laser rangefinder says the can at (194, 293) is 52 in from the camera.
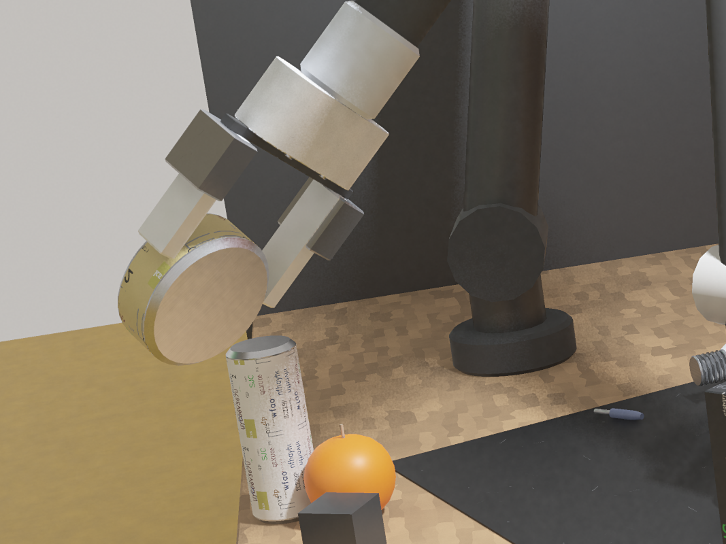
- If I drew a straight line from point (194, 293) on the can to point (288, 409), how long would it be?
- It comes to 17.8 in.
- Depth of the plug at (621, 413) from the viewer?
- That's 75.4 in.
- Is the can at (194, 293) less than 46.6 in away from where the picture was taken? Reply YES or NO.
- NO
